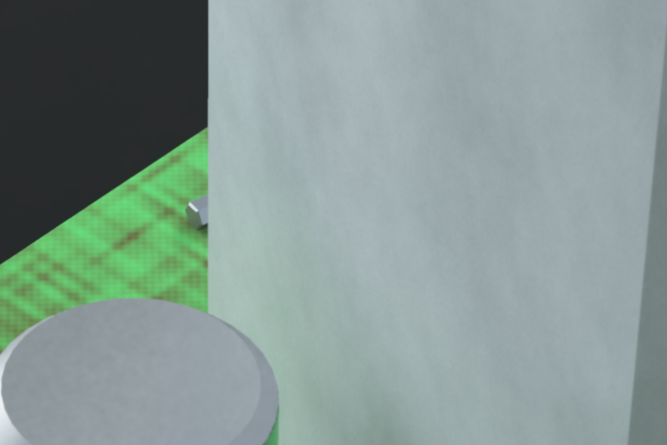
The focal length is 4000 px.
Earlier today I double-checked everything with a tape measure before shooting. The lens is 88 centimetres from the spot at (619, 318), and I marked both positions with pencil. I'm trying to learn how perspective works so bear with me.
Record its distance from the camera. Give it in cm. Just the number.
88
